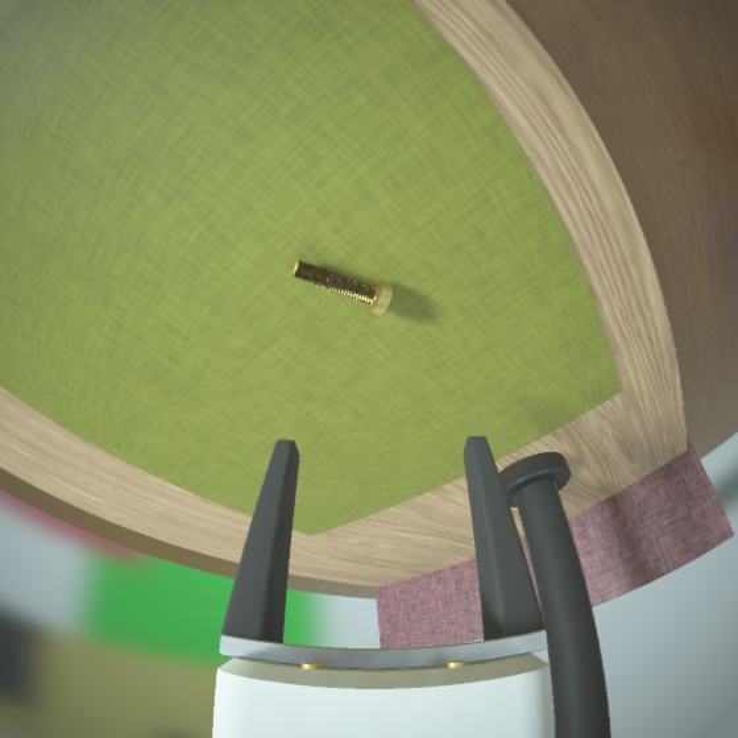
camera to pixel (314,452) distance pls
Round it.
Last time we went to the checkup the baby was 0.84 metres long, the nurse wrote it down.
0.3 metres

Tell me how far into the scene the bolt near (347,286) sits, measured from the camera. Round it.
0.17 metres

